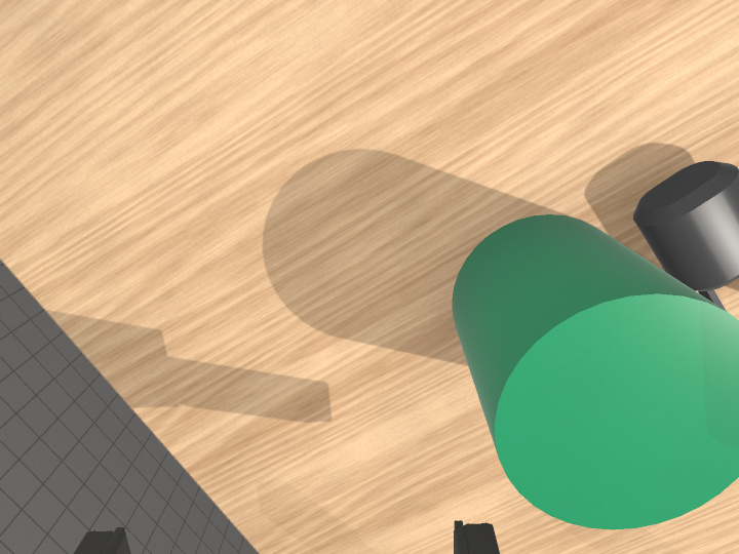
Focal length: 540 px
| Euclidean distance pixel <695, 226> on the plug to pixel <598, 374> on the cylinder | 2.1 inches |
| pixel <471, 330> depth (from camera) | 4.6 inches |
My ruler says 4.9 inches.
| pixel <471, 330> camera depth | 4.9 inches |
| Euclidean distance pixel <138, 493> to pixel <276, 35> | 26.3 inches |
